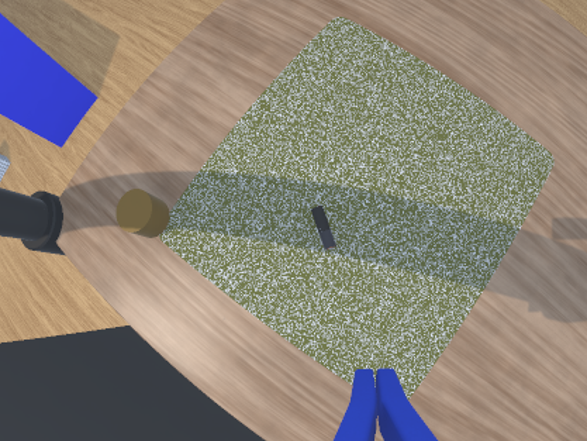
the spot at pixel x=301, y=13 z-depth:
499 mm
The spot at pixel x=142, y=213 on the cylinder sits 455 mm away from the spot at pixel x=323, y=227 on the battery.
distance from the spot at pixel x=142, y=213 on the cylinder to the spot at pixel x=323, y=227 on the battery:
455 mm
